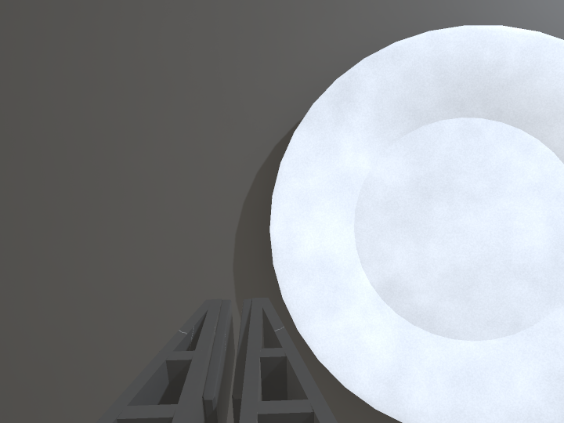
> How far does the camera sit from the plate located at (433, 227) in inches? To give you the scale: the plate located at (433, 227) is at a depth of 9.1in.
9.1in
